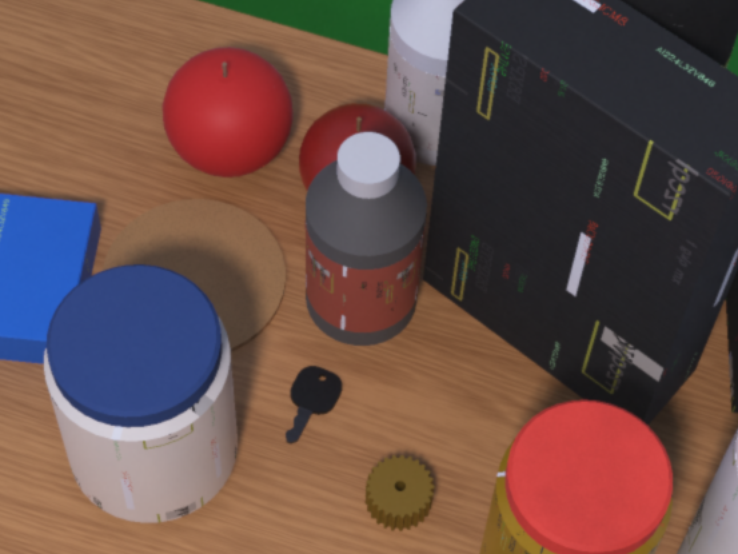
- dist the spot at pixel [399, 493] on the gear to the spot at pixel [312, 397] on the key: 0.077 meters
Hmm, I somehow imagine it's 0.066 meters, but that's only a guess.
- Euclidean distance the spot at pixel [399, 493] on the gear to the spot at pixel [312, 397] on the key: 0.077 meters
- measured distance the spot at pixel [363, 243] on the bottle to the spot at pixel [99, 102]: 0.239 meters
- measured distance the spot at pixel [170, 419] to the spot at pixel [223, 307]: 0.157 meters
